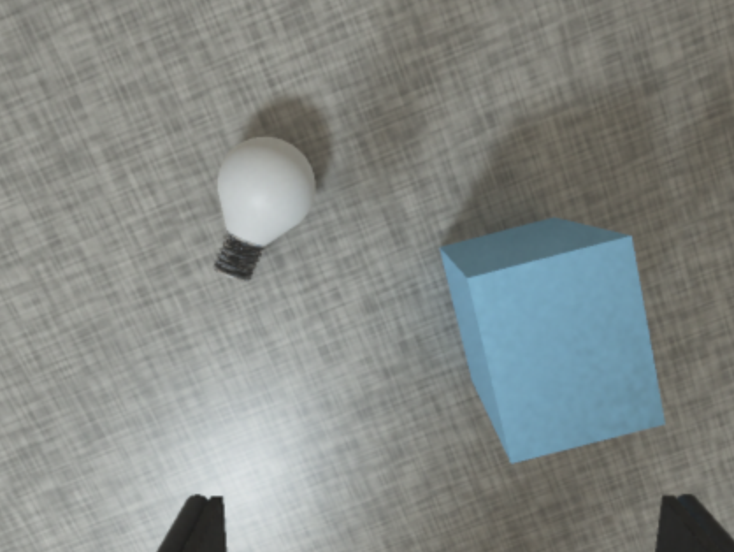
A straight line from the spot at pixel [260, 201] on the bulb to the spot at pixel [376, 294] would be 0.05 meters long.
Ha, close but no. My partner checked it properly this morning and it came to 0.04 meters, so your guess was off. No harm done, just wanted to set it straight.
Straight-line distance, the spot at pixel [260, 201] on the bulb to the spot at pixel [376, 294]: 0.04 meters.
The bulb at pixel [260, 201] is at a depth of 0.12 meters.
